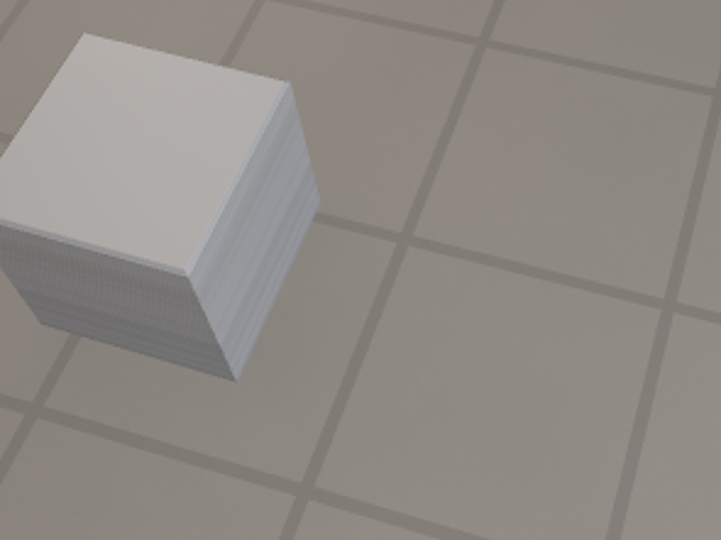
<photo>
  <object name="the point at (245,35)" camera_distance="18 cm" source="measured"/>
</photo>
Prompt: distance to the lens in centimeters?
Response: 18

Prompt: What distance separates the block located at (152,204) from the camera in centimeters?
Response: 13.2

